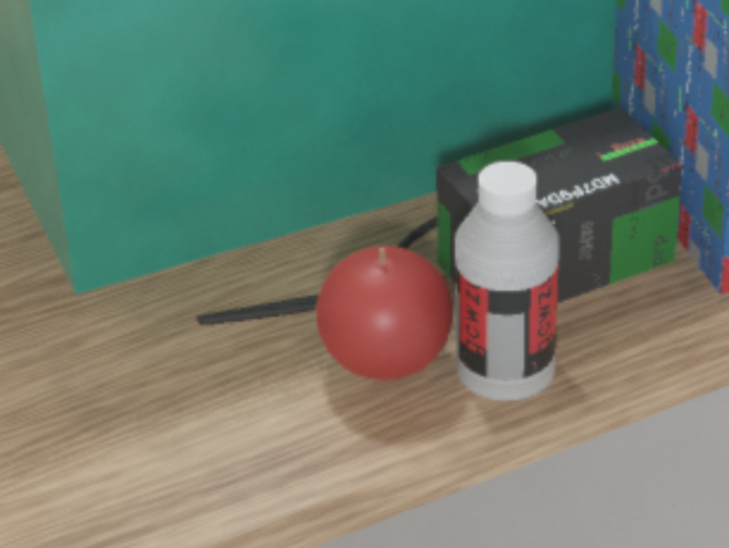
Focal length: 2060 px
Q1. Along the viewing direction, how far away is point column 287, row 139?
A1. 1.212 meters

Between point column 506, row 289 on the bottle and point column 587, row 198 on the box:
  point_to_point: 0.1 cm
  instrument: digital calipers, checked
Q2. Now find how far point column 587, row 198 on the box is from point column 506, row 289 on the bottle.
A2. I think there's been a mix-up: it looks like 0.103 meters, not 0.1 cm.

